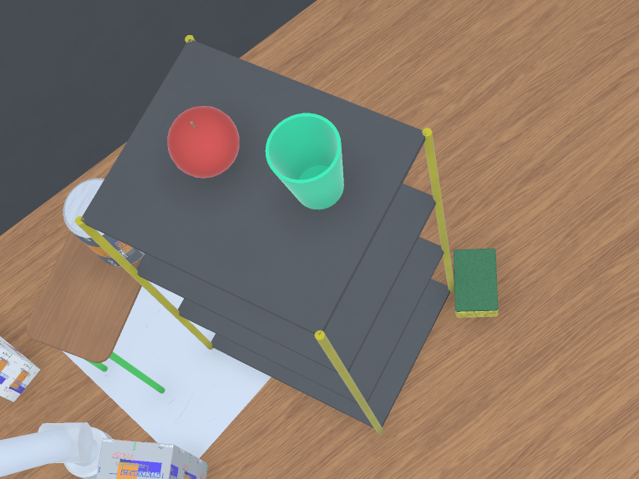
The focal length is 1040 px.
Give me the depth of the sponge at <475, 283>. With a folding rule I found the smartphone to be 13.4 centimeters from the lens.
Around 140.9 centimeters.
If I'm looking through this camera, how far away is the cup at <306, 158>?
Roughly 98.1 centimeters from the viewpoint.
